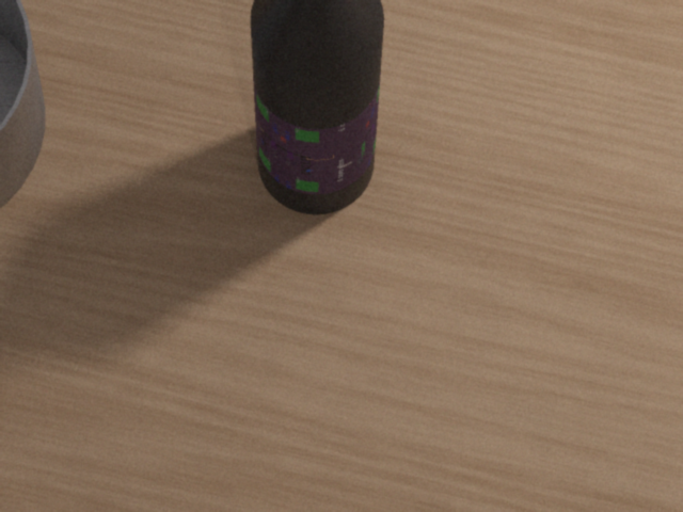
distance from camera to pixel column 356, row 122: 1.51 m
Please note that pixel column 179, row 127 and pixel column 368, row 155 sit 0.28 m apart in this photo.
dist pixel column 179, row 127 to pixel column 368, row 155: 0.28 m
